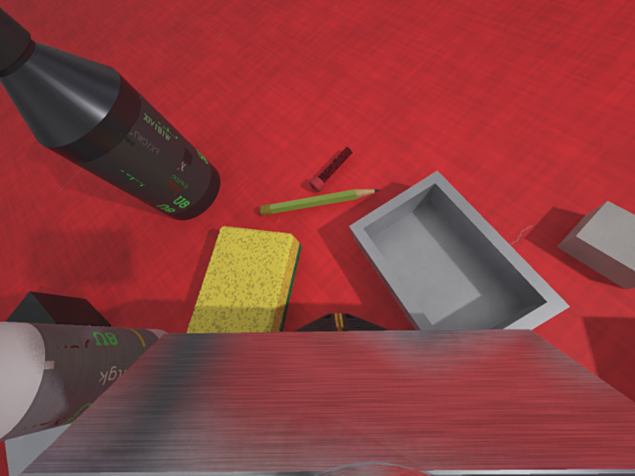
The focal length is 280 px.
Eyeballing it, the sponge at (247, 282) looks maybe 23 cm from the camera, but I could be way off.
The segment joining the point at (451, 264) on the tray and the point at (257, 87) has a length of 26 cm.
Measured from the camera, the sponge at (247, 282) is 19 cm away.
